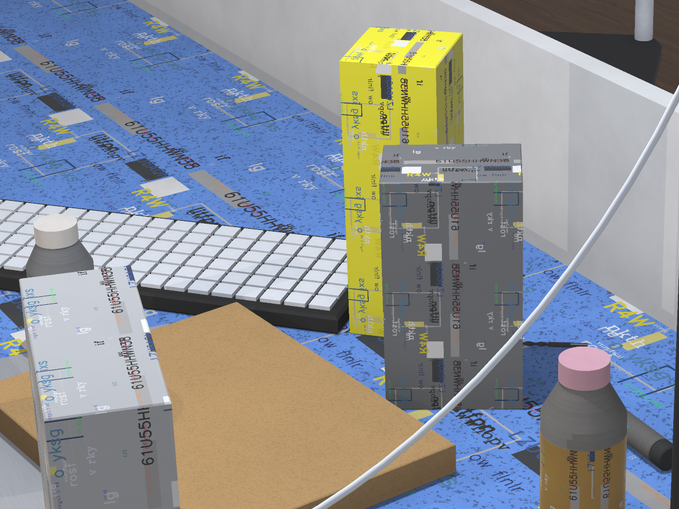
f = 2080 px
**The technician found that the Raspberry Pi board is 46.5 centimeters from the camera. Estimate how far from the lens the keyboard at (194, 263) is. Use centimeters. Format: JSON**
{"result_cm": 156.9}

